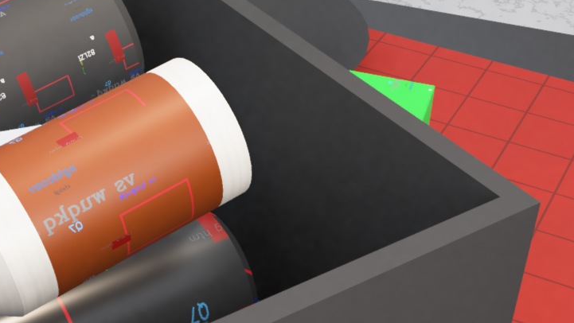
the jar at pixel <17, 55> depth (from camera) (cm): 56
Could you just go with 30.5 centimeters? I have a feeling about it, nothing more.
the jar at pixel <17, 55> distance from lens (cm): 56
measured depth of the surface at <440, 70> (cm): 87
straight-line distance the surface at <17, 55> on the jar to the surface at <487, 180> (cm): 24.6
